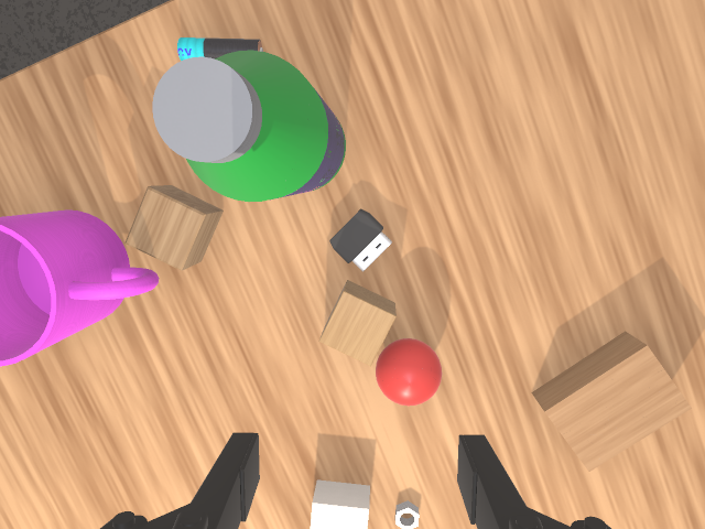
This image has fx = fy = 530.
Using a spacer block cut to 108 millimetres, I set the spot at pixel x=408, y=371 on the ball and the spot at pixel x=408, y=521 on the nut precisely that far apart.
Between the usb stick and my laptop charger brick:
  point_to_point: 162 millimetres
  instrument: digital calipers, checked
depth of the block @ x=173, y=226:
258 millimetres.
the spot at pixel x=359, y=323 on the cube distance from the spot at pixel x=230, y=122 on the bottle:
154 millimetres.
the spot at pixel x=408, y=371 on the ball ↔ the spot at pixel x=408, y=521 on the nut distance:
108 millimetres.
